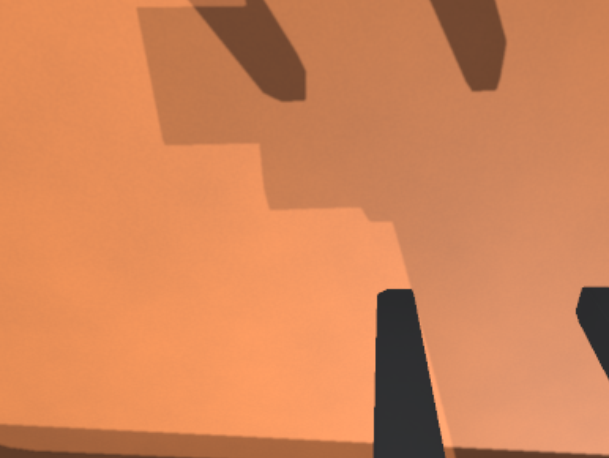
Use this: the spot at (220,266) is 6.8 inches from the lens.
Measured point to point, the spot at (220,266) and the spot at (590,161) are 4.7 inches apart.
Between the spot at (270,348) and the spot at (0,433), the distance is 4.6 inches.
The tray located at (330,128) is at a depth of 5.6 inches.
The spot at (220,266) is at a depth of 6.8 inches.
